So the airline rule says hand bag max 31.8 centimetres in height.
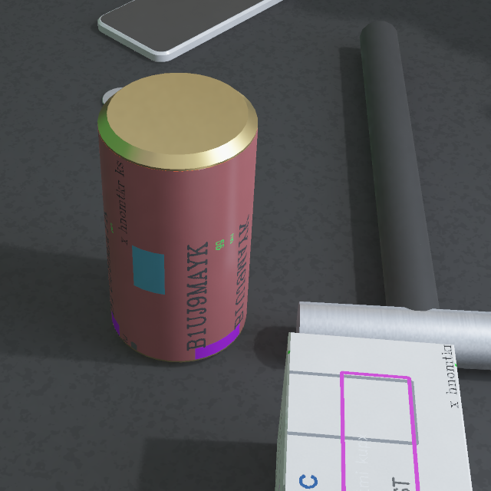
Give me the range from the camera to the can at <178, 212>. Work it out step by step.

True size ≈ 6.3 cm
Edges: (104, 217), (252, 217)
Size in pixels = 252 - 104 = 148 px
Focal length ≈ 990 px
Distance = focal length * true size / size in pixels = 990 * 6.3 / 148 = 42.1 cm
